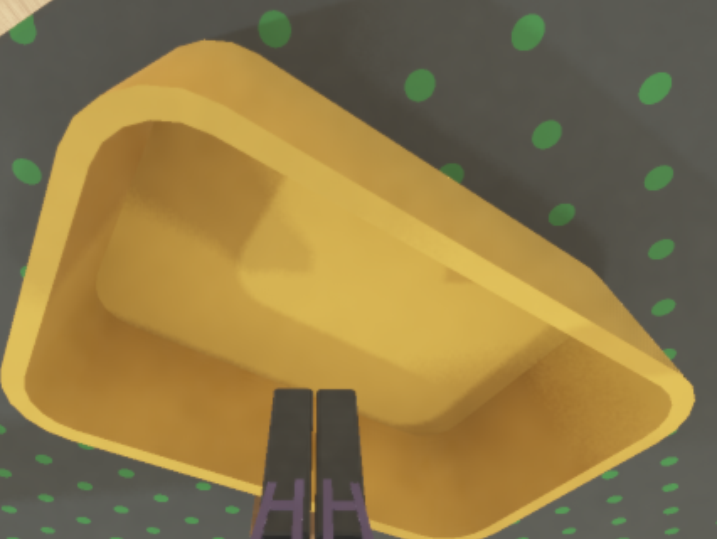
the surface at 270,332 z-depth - 6.1 in
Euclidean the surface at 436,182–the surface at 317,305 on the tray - 2.3 in
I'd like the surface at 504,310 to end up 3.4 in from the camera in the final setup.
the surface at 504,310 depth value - 6.2 in
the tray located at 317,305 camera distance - 5.9 in
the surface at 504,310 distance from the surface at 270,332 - 3.3 in
